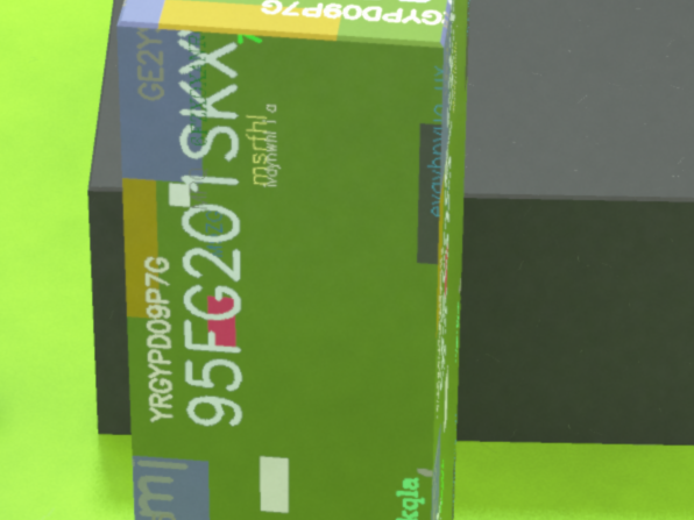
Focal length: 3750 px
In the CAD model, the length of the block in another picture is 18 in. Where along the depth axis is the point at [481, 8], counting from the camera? About 39 in from the camera.
